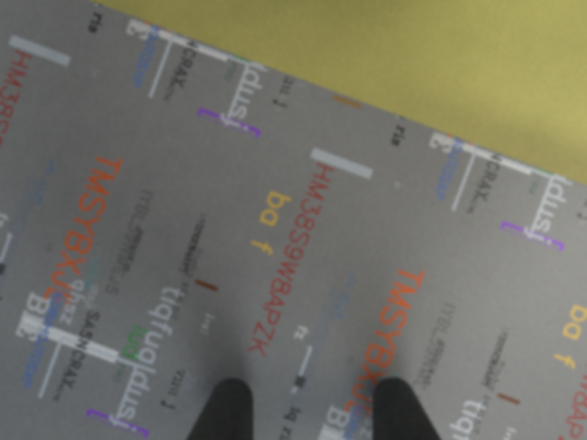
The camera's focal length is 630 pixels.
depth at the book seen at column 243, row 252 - 7 inches
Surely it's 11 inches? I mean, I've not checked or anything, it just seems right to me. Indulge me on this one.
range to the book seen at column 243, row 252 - 7 inches
